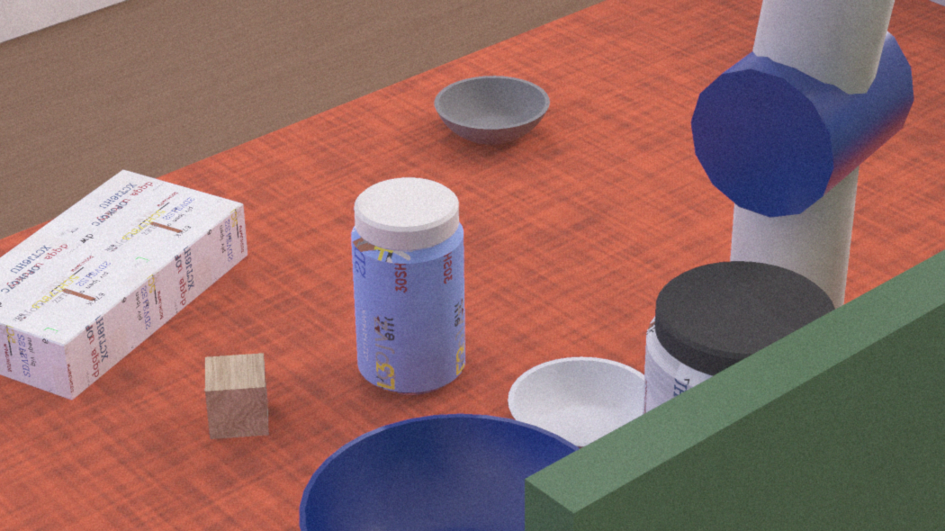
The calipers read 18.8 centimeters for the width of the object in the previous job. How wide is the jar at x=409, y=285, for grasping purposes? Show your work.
Distance from the camera ≈ 105.7 cm
Edge pixels: (354, 287), (464, 284)
Span in pixels = √((464 − 354)² + (287 − 284)²) = 110 px
Focal length ≈ 1960 px
True span = distance from the camera × span in pixels ÷ focal length = 105.7 × 110 ÷ 1960 = 5.9 cm
